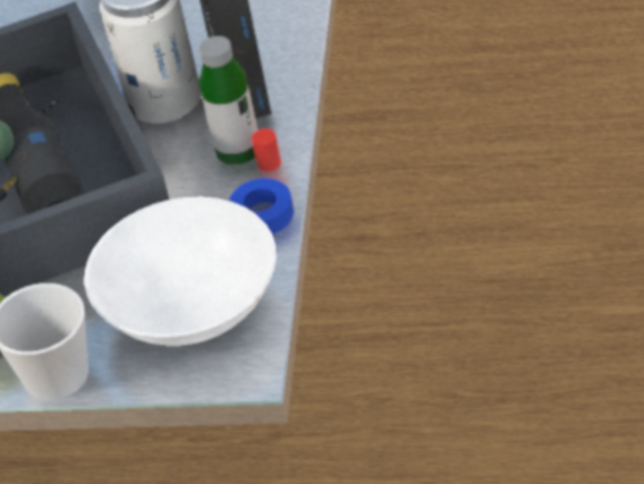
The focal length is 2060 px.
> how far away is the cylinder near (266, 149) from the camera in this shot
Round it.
~200 cm
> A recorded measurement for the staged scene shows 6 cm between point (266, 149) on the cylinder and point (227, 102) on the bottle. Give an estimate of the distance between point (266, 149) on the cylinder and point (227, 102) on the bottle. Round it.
6 cm
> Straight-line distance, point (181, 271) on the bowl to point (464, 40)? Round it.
~121 cm
